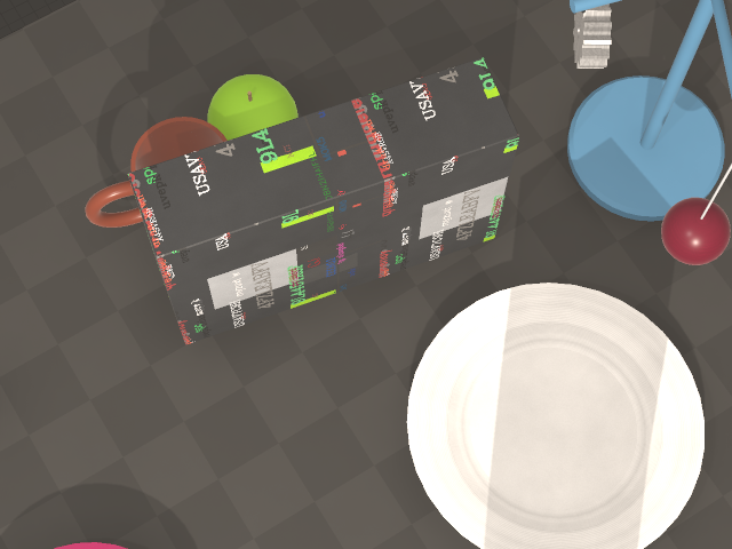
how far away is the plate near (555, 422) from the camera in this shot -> 96.2 cm.
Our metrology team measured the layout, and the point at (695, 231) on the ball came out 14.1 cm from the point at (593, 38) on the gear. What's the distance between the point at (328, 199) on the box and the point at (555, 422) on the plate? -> 23.2 cm.
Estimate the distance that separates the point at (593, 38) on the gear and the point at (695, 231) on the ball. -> 14.1 cm.
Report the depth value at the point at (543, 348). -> 97.7 cm.
